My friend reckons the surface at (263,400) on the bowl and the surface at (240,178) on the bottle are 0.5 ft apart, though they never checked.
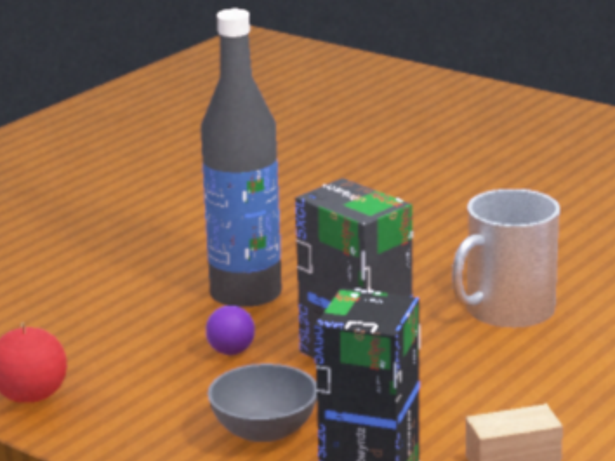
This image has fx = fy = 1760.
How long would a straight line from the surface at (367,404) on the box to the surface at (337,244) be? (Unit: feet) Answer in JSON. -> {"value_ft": 0.8}
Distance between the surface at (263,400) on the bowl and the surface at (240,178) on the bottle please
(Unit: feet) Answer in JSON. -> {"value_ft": 0.8}
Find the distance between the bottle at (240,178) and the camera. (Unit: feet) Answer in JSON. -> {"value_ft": 5.8}
